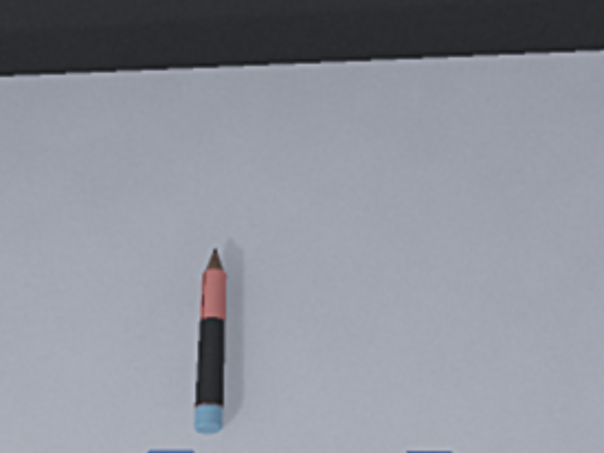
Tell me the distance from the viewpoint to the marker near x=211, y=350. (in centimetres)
About 32.9 cm.
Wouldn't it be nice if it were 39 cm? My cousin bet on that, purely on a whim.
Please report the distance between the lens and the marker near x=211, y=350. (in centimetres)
About 32.9 cm.
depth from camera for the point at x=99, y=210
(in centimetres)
About 41.5 cm.
